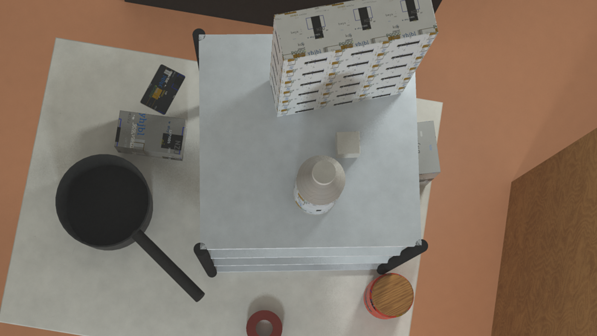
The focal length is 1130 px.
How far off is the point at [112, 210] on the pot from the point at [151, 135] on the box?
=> I get 0.16 m.
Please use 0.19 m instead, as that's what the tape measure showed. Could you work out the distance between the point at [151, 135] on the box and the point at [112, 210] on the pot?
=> Straight line: 0.19 m.
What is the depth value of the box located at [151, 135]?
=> 2.42 m.
